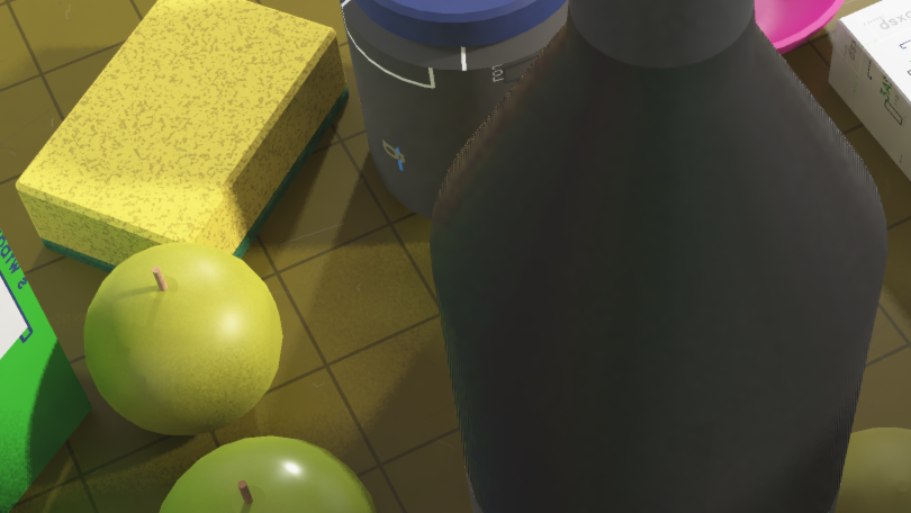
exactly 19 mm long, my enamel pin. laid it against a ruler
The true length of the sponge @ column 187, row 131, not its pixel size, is 117 mm.
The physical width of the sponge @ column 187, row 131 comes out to 79 mm.
